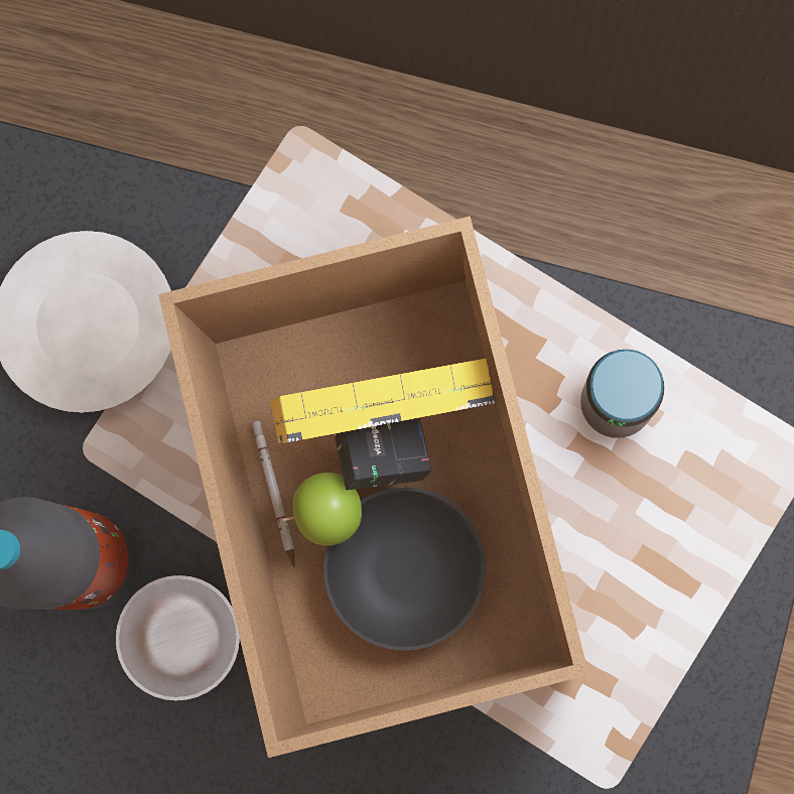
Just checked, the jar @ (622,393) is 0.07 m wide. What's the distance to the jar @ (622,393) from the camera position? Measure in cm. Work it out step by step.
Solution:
Actual size ~ 7.0 cm (from the question)
Edges: (587, 376), (656, 411)
Size in the image = sqrt((656 - 587)**2 + (411 - 376)**2) = 77 px
Focal length ~ 1770 px
Distance from the camera = focal length * actual size / size in the image = 1770 * 7.0 / 77 = 160.9 cm
